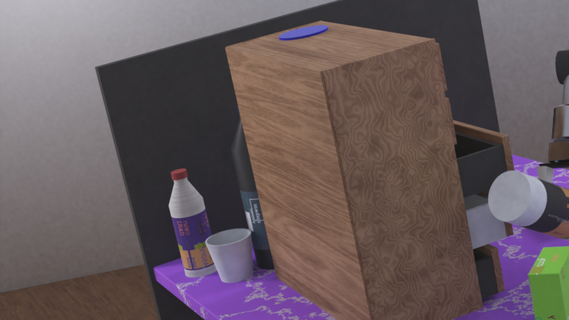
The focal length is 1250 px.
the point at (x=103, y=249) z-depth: 5.3 meters.
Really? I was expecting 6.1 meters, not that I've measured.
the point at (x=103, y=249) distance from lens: 5.3 meters.
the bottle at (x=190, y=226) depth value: 2.3 meters.
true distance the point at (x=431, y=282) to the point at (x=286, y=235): 0.3 meters.
